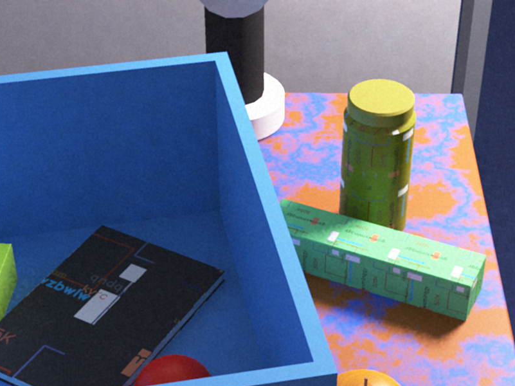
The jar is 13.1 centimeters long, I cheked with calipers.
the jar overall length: 13.1 centimeters
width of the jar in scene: 6.3 centimeters
